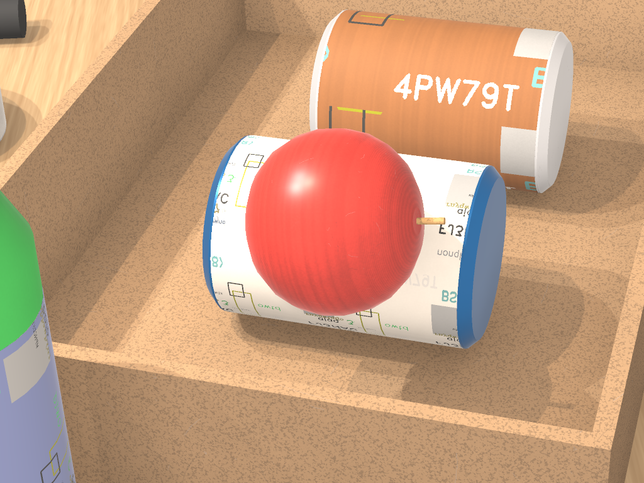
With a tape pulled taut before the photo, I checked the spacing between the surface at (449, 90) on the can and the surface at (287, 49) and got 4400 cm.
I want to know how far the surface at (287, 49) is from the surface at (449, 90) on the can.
4400 cm can't be right. It looks like about 18.4 cm.

